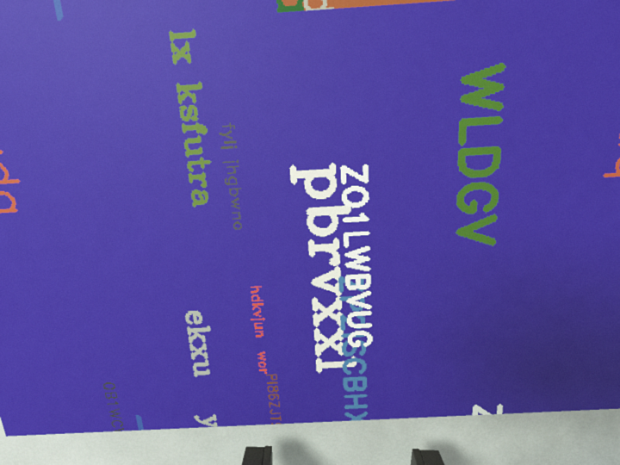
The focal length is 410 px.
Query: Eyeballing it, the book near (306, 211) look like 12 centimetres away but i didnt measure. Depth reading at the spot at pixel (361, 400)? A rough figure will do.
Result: ~11 centimetres
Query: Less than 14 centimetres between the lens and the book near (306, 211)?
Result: yes
